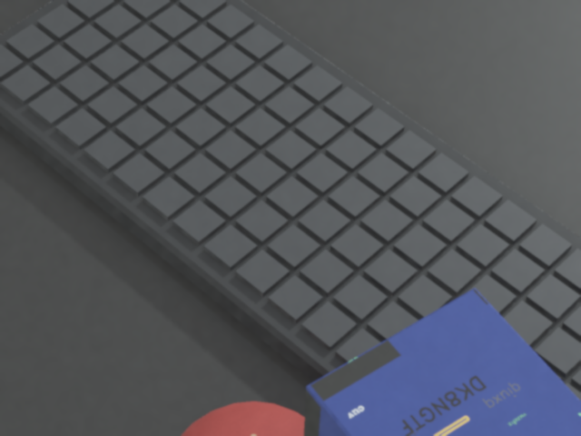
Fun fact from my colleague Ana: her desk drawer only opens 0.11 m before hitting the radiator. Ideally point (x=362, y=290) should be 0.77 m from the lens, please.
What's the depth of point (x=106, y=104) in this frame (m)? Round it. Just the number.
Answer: 0.71
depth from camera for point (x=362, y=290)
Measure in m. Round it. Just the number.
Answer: 0.65
